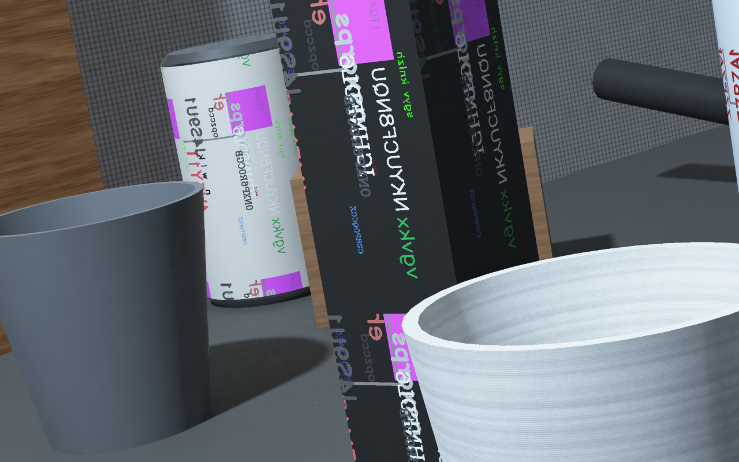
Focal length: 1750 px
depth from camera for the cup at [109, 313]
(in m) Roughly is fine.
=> 0.61 meters.
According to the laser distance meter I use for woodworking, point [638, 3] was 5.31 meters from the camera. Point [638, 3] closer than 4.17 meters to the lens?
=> No.
